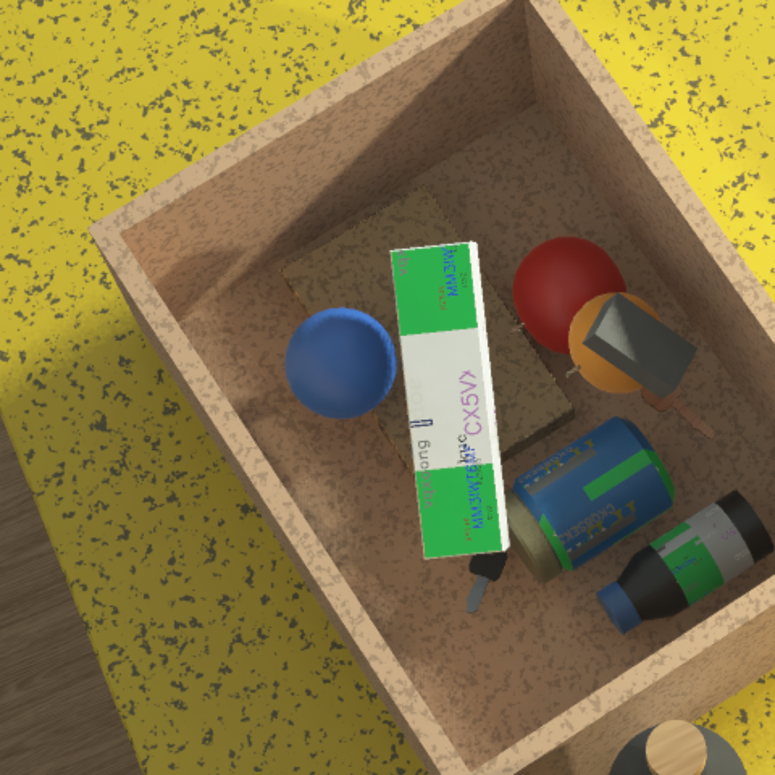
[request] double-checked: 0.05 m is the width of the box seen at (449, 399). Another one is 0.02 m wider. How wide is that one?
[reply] 0.07 m
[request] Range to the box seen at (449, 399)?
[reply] approx. 1.77 m
